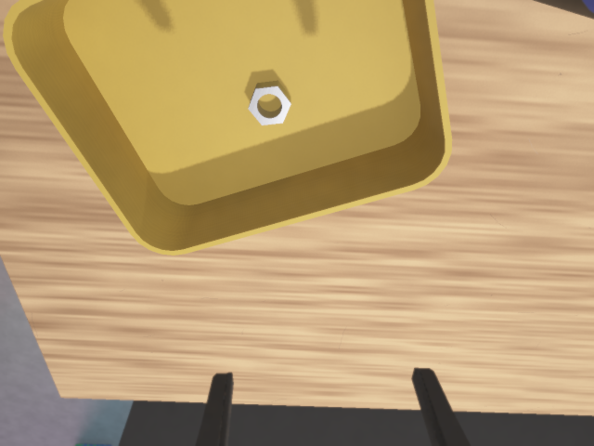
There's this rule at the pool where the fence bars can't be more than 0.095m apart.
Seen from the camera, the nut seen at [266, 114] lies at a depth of 0.186m.
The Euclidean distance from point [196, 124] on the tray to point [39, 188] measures 0.092m.
